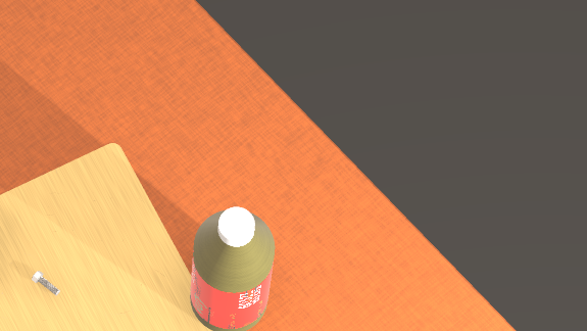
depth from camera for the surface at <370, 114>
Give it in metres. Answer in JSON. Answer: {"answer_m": 3.69}
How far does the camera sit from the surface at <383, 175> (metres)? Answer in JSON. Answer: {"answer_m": 3.66}
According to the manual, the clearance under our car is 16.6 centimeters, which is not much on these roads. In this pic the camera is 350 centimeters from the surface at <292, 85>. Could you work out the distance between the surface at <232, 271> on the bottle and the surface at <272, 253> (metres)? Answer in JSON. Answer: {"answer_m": 0.04}
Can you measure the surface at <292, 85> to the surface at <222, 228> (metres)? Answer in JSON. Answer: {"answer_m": 1.12}
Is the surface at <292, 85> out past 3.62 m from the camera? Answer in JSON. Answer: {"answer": false}
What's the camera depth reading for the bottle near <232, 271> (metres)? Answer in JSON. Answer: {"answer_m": 2.42}
